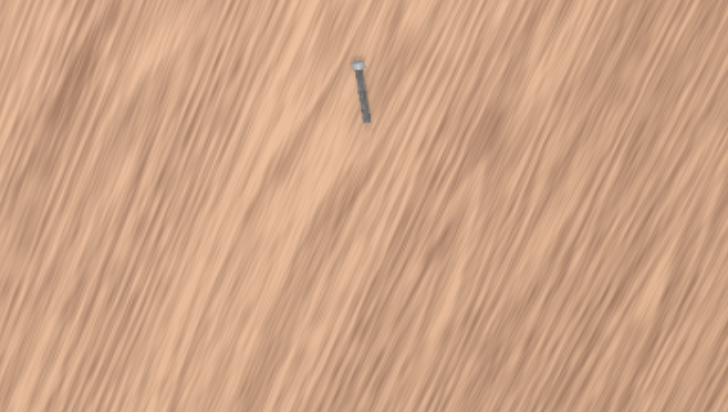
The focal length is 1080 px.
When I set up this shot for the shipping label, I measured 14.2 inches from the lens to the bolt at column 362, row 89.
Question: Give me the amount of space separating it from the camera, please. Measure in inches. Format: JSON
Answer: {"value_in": 14.2}

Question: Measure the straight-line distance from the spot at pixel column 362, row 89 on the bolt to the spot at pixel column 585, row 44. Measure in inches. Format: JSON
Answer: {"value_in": 3.1}

